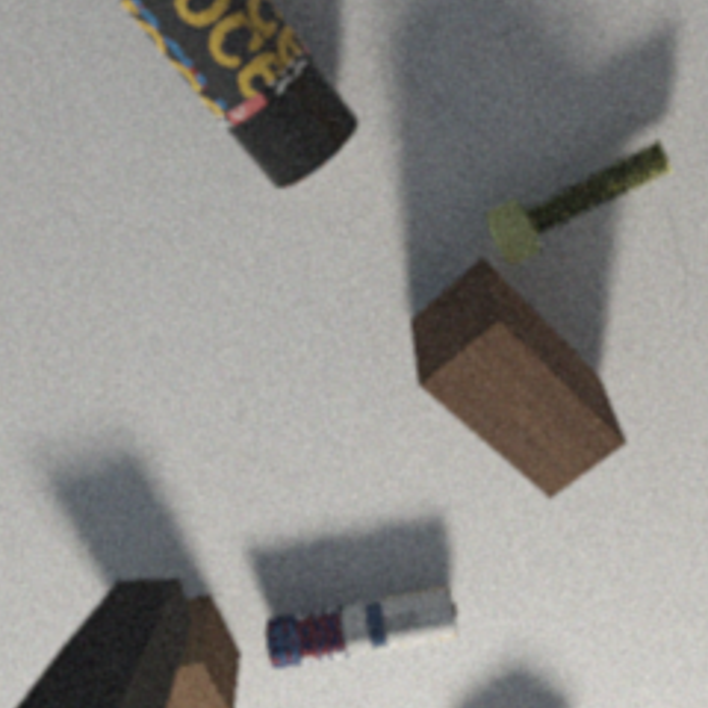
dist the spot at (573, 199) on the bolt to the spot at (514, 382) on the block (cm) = 4.9
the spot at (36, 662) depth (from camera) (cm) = 34.8
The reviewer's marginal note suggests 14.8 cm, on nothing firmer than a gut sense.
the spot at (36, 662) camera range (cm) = 34.8
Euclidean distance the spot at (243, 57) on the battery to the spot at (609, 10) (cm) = 8.9
